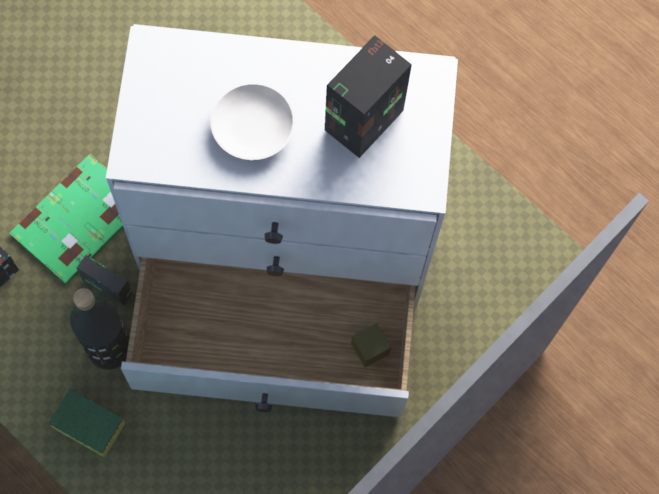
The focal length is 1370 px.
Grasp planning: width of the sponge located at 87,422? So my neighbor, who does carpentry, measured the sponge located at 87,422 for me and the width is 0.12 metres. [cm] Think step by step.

Real size = 12.0 cm (from the question)
There's nothing to calculate: the width is 12.0 cm.
